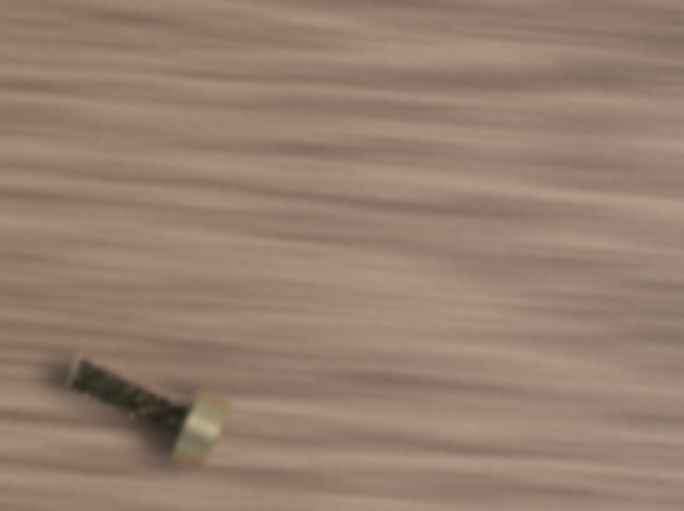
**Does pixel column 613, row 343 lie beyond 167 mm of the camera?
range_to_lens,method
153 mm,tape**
No.

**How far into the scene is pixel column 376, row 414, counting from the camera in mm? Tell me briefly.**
It's 149 mm away.

